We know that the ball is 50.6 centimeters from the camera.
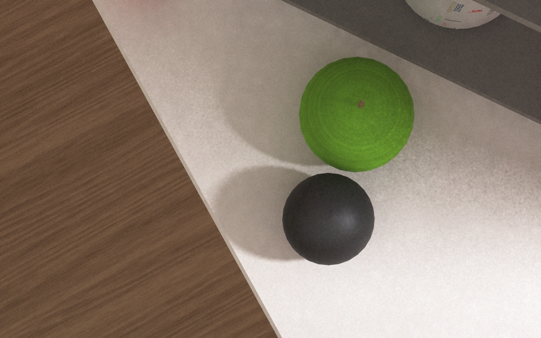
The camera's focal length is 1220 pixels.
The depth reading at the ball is 50.6 centimeters.
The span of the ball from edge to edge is 3.9 centimeters.
